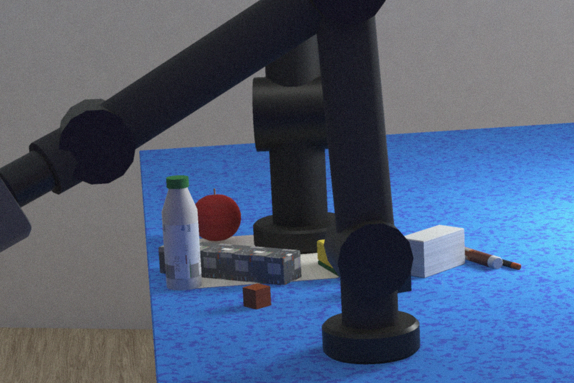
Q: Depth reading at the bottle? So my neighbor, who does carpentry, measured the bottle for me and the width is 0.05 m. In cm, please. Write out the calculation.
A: True size ~ 5.0 cm (from the question)
Edges: (162, 233), (198, 231)
Apparent size = sqrt((198 - 162)**2 + (233 - 231)**2) = 36 px
Focal length ~ 1580 px
Distance from the camera = focal length * true size / apparent size = 1580 * 5.0 / 36 = 219.4 cm
